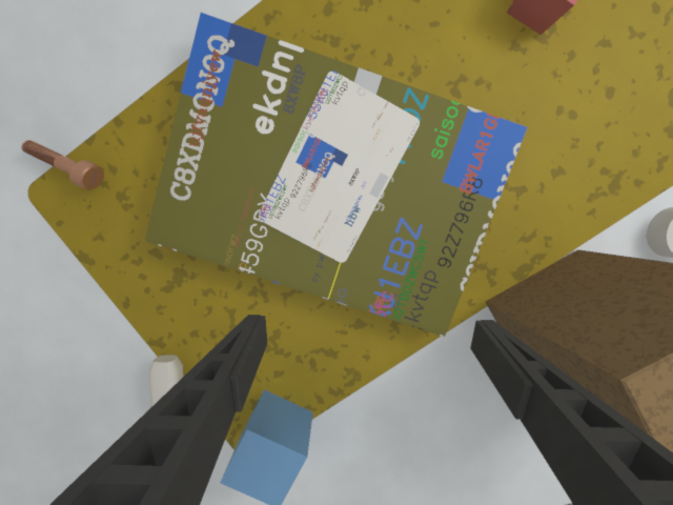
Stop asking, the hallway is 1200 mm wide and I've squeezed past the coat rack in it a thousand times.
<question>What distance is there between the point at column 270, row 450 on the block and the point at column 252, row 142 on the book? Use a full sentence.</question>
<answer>A string stretched from the point at column 270, row 450 on the block to the point at column 252, row 142 on the book would measure 164 mm.</answer>
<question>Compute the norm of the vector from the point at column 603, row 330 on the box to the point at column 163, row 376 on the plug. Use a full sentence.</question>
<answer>Between the point at column 603, row 330 on the box and the point at column 163, row 376 on the plug, the distance is 222 mm.</answer>
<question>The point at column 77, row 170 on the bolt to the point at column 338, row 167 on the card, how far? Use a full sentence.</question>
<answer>In the real scene, the point at column 77, row 170 on the bolt and the point at column 338, row 167 on the card are separated by 141 mm, point to point.</answer>
